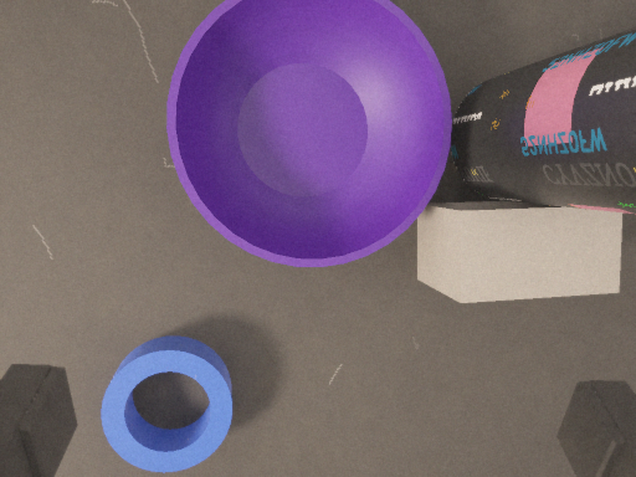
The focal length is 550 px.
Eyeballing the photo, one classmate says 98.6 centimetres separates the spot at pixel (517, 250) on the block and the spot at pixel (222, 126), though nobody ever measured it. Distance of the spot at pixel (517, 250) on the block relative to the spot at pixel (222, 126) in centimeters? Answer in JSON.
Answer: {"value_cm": 11.9}
